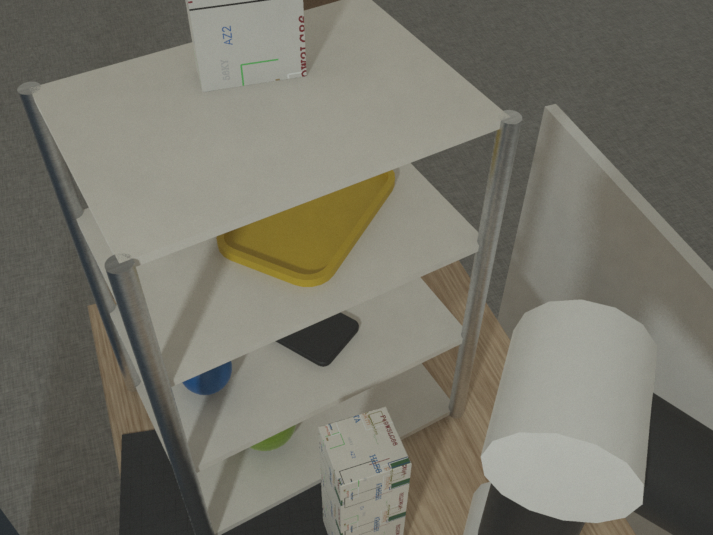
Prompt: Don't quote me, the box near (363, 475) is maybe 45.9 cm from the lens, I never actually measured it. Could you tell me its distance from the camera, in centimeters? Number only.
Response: 73.2

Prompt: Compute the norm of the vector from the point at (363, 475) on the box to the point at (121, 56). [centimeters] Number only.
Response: 249.8

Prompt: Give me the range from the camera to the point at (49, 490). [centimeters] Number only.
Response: 169.3

